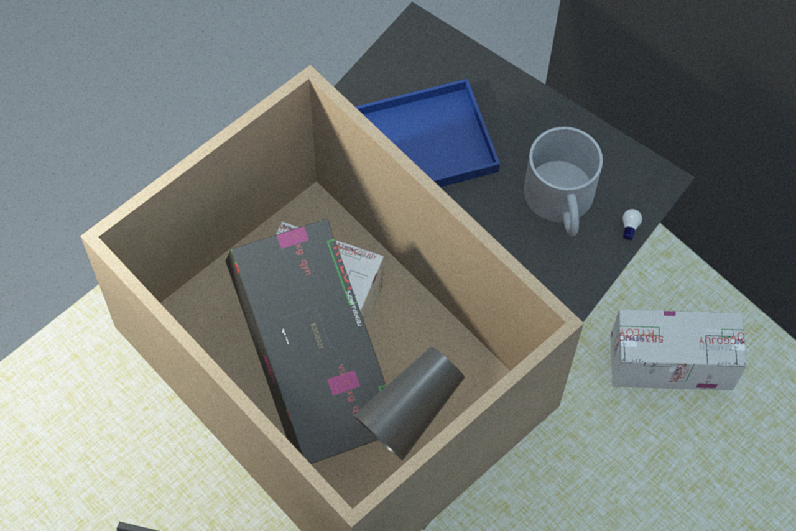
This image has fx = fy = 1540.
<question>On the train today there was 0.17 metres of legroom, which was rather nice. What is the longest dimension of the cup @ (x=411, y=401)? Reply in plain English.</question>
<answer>The true length of the cup @ (x=411, y=401), not its pixel size, is 0.11 metres.</answer>
